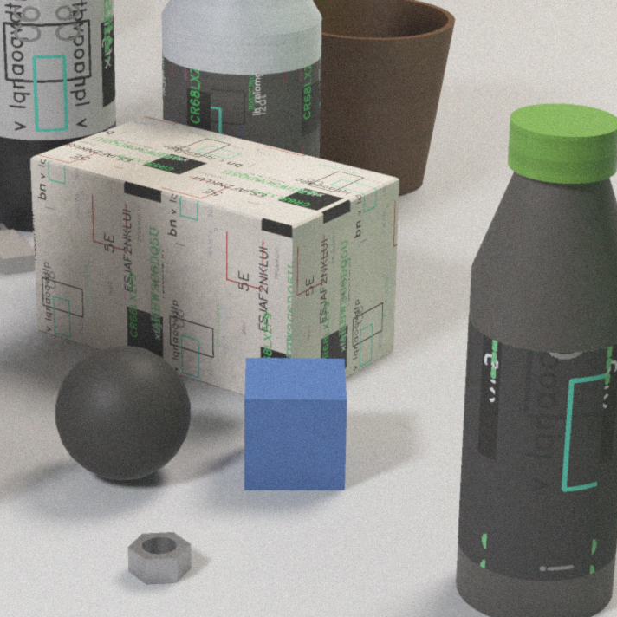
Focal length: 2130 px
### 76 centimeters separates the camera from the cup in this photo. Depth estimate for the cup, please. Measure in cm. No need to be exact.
76 centimeters

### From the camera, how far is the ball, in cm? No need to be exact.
Roughly 55 centimeters

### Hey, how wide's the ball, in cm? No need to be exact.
Roughly 3 centimeters

